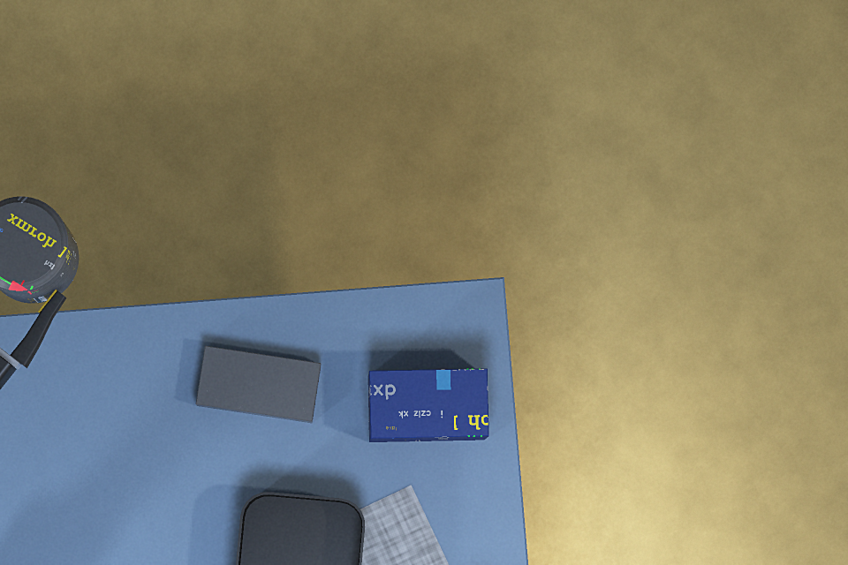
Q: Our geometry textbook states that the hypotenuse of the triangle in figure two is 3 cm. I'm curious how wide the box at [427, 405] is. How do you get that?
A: Depth ≈ 249.8 cm
Edges: (427, 370), (429, 441)
Apparent span = √((429 − 427)² + (441 − 370)²) = 71 px
Focal length ≈ 2580 px
Actual span = depth × apparent span / focal length = 249.8 × 71 / 2580 = 6.9 cm
